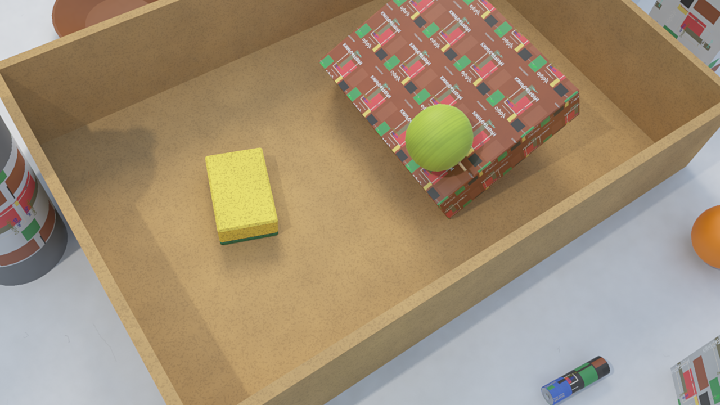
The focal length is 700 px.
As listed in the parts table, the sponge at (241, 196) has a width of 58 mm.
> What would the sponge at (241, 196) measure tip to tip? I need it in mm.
about 93 mm
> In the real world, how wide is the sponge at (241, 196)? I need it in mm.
58 mm
